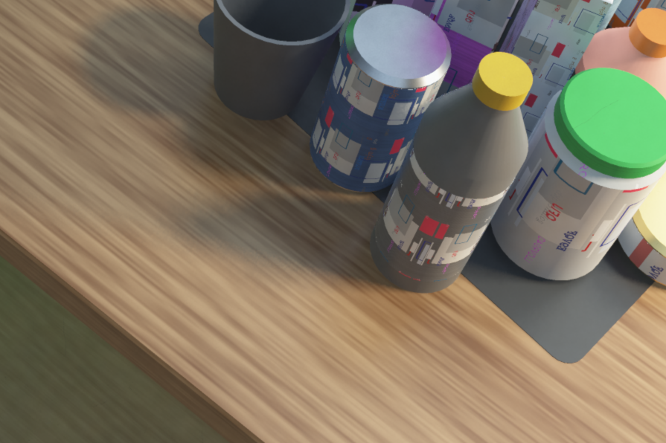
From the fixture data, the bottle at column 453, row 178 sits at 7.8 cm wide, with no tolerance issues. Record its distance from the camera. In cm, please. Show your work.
Physical size = 7.8 cm (given)
Edges: (410, 145), (503, 197)
Size in pixels = √((503 − 410)² + (197 − 145)²) = 107 px
Focal length ≈ 1300 px
Distance from the camera = focal length × physical size ÷ size in pixels = 1300 × 7.8 ÷ 107 = 94.8 cm
